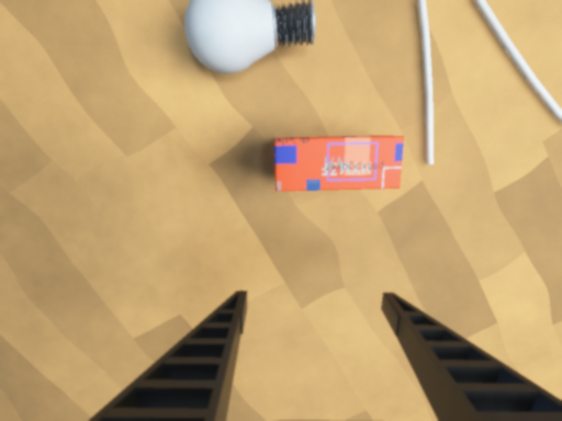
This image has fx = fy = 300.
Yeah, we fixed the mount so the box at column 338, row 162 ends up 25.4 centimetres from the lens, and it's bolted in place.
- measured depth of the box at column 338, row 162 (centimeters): 25.4
